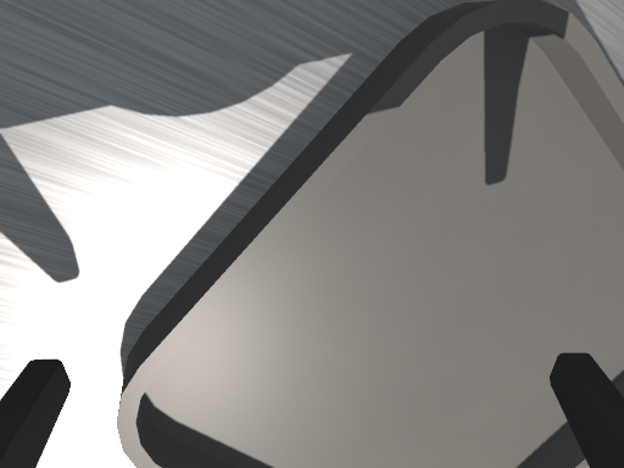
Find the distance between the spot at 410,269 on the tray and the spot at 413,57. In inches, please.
2.2
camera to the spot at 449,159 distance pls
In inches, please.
4.8
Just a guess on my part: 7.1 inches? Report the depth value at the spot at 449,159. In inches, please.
4.8
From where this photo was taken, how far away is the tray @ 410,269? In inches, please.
5.2
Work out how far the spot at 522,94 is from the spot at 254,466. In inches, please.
5.1
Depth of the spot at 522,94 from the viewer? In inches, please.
4.7
